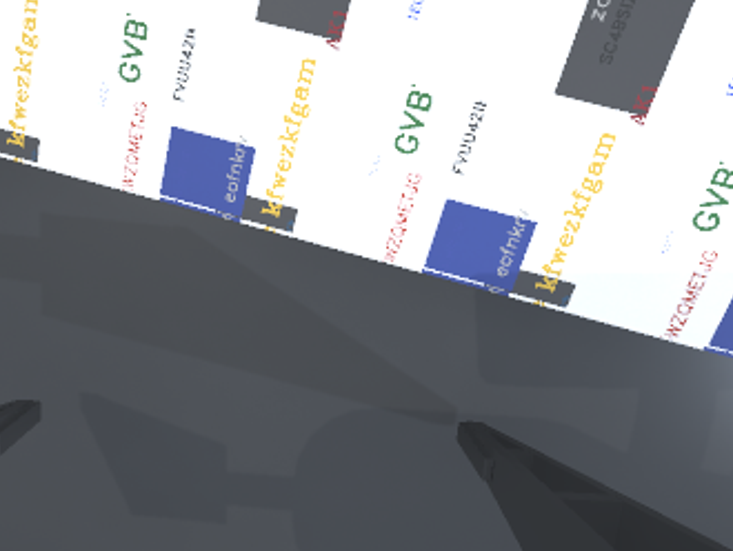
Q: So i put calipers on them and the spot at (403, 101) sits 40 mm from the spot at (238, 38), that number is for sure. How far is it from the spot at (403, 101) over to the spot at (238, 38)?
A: 40 mm
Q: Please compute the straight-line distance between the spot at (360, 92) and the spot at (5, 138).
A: Approx. 90 mm
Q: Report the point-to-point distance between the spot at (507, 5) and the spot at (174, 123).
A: Approx. 78 mm
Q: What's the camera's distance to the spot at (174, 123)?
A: Approx. 134 mm
